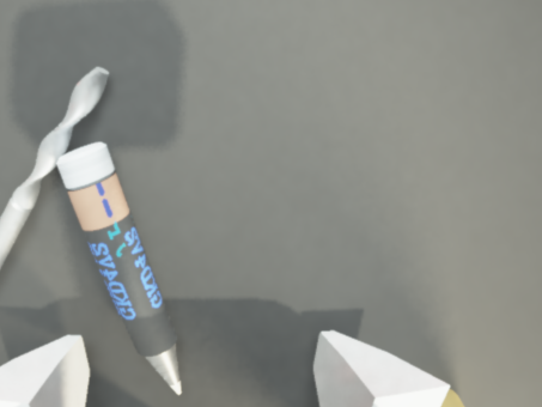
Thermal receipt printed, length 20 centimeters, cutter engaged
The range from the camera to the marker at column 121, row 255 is 10.5 centimeters.
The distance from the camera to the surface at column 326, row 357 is 12.5 centimeters.
